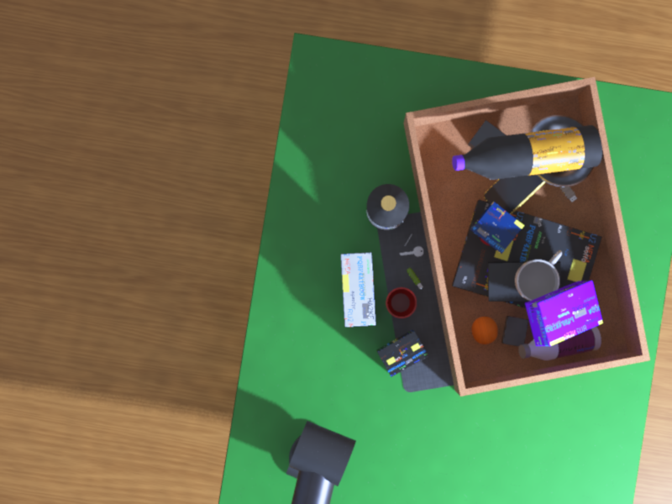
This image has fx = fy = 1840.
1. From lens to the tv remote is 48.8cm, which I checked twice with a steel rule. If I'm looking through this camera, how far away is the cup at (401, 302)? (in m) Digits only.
4.03
